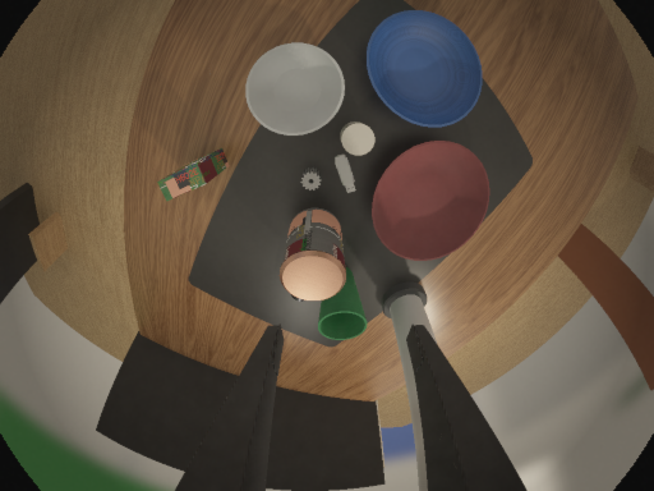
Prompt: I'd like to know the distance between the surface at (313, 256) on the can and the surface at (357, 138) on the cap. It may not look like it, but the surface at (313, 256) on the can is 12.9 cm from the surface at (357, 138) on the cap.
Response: 12.9 cm.

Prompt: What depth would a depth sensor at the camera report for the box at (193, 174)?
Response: Roughly 20.1 cm.

